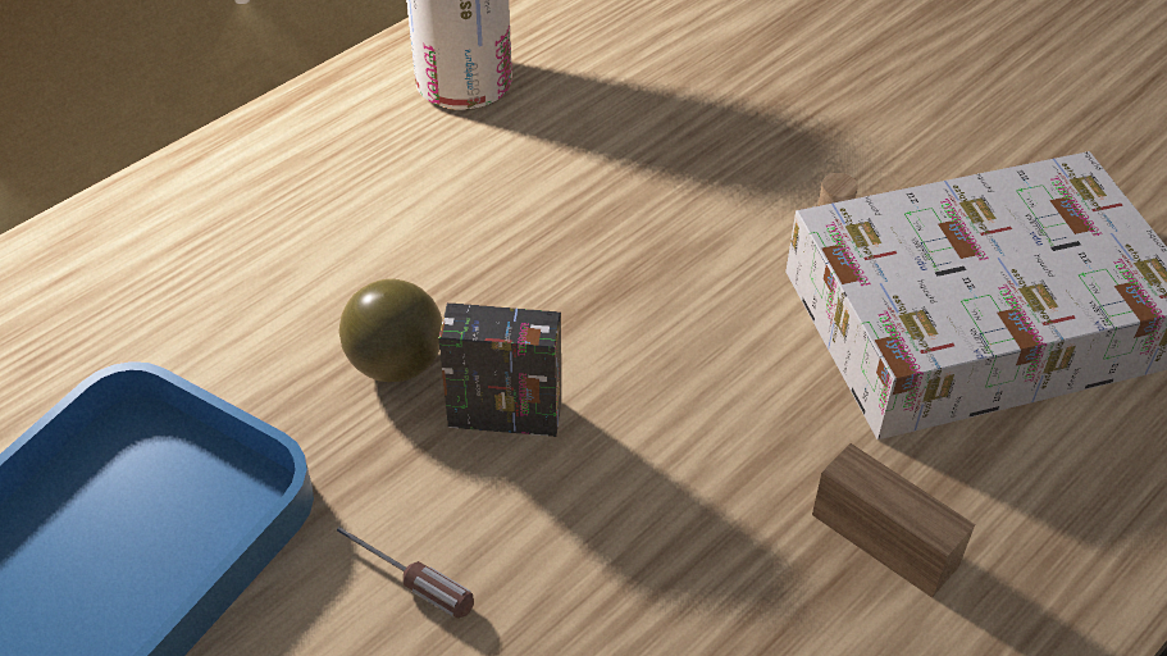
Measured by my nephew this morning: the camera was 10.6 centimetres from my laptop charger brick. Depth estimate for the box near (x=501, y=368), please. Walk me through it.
True size ≈ 7.2 cm
Edges: (441, 364), (560, 374)
Apparent size = sqrt((560 - 441)^2 + (374 - 364)^2) = 119 px
Focal length ≈ 1390 px
Depth = focal length * true size / apparent size = 1390 * 7.2 / 119 = 84.1 cm
